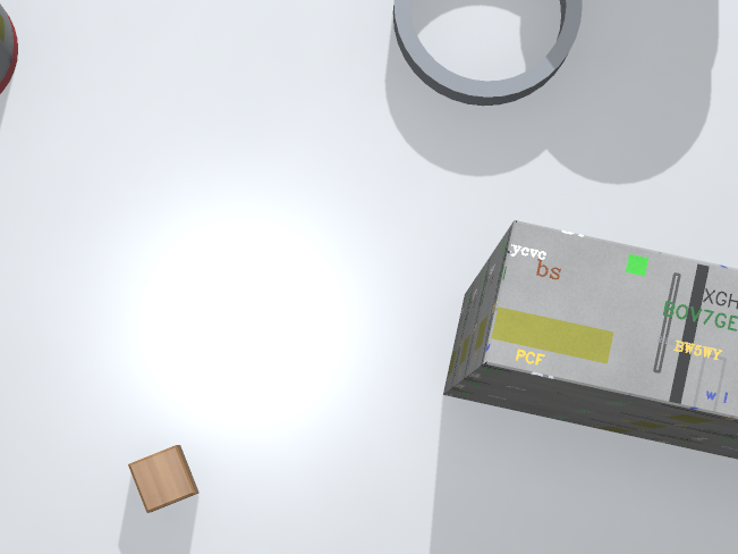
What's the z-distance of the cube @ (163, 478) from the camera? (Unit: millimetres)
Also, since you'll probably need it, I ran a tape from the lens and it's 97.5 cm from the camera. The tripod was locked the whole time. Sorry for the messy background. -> 975 mm.
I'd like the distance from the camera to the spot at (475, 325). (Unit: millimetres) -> 821 mm.
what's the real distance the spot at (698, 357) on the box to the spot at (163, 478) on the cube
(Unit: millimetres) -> 353 mm.
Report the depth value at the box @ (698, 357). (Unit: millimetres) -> 701 mm.
